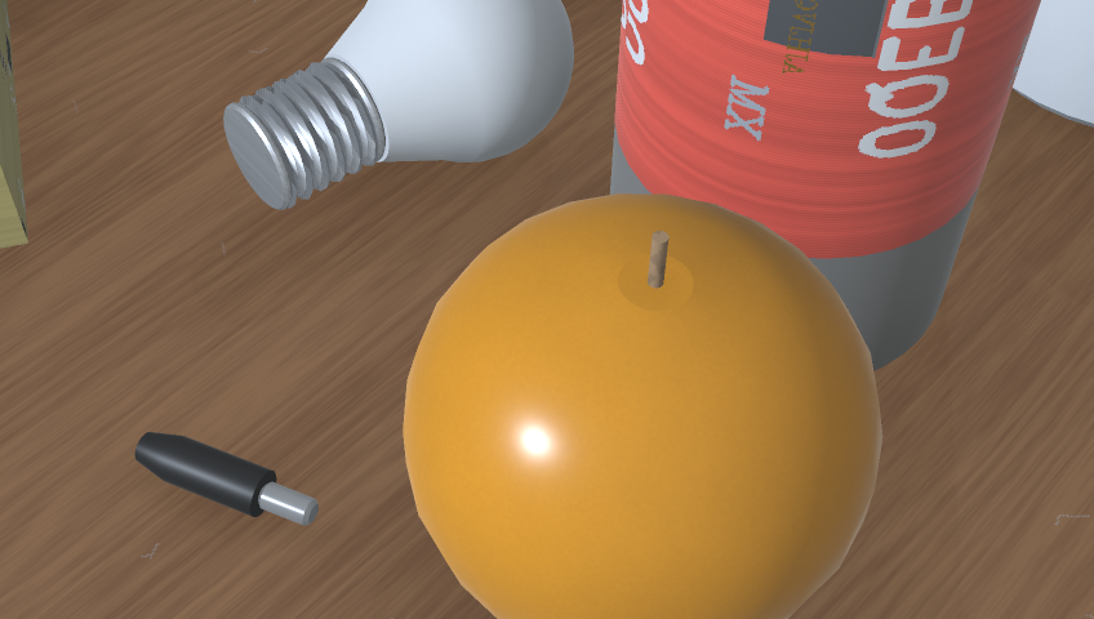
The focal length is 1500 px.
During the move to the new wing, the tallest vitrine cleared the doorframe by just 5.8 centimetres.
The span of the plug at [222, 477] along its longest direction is 3.9 centimetres.
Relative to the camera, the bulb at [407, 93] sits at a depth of 32 centimetres.
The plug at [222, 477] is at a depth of 28.7 centimetres.
